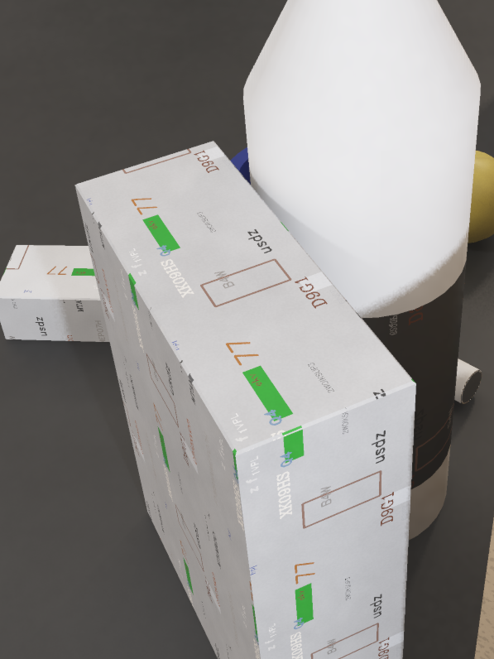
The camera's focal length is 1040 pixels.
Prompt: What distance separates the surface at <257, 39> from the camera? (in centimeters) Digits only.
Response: 90.5

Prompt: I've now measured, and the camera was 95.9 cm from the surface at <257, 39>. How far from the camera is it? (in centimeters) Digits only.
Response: 95.9

